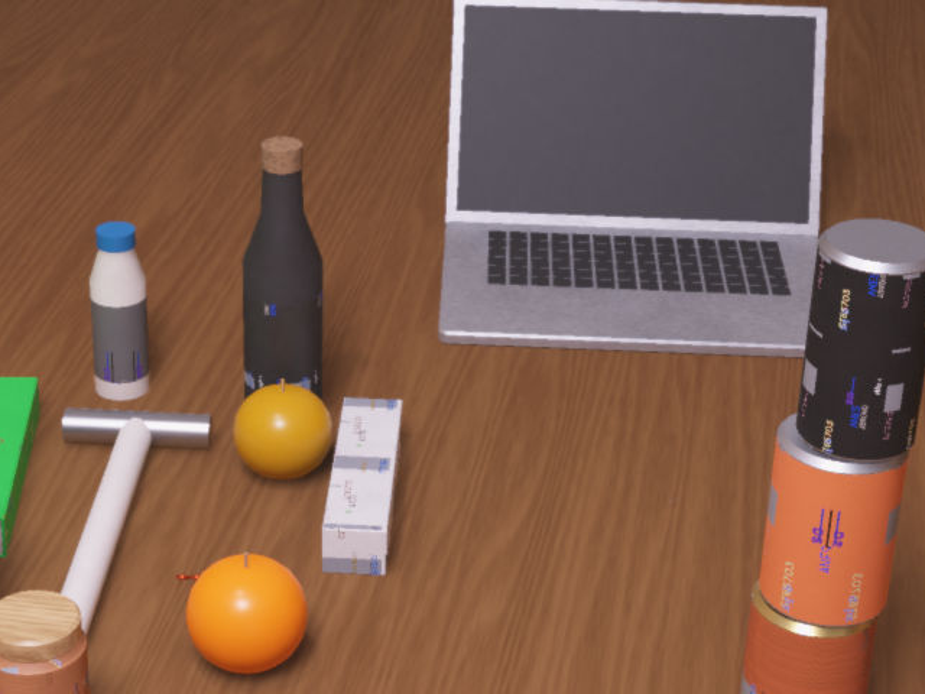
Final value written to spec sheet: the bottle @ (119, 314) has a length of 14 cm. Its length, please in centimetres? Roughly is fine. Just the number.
14
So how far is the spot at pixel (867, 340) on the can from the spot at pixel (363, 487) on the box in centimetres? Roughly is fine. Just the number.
45
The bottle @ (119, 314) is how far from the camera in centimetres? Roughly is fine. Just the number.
160
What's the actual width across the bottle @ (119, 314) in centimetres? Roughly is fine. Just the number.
4
